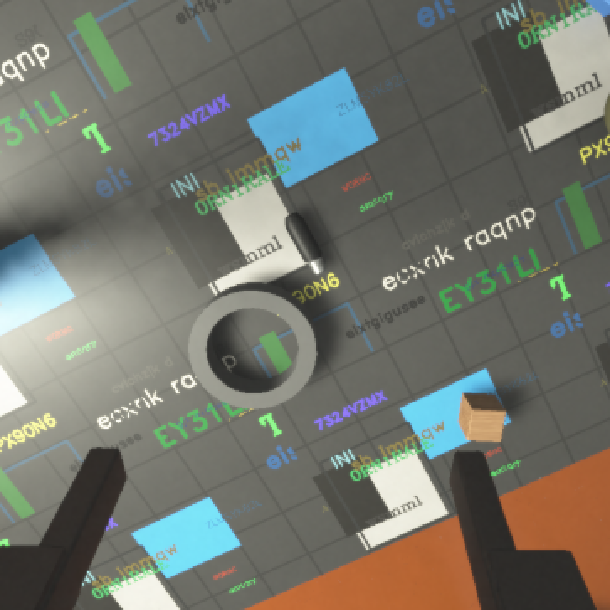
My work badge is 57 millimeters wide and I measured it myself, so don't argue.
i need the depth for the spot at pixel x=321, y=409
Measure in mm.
458 millimeters.
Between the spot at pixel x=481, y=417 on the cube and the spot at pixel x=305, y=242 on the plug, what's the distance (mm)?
211 millimeters.
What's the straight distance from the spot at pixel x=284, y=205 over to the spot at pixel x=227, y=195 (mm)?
47 millimeters.
